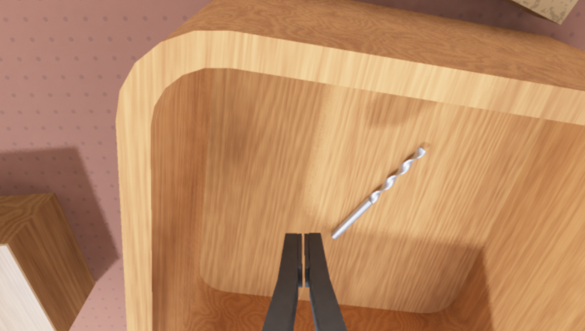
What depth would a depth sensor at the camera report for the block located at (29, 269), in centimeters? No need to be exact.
Its depth is about 18 centimeters.
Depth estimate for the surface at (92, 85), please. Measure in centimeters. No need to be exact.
18 centimeters from the camera.
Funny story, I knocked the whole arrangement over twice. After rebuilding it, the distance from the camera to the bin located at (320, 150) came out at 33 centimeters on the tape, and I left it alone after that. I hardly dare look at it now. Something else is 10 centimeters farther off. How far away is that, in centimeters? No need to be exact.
That comes to 43 centimeters.
